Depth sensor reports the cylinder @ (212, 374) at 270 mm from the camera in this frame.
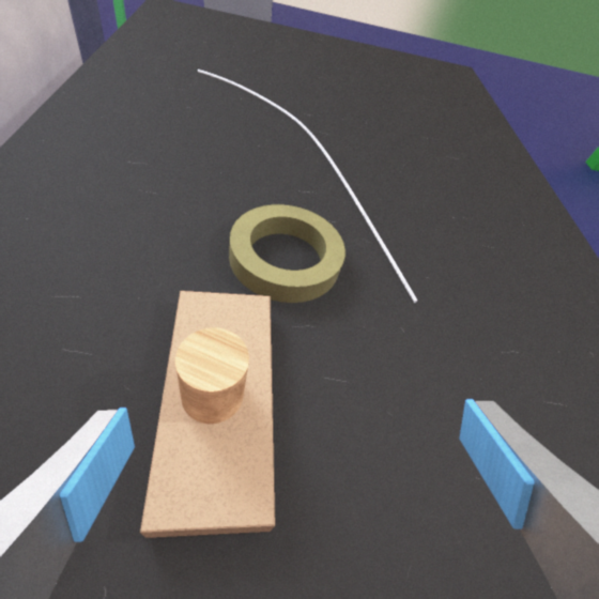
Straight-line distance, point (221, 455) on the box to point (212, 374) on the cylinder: 74 mm.
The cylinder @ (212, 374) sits 270 mm from the camera.
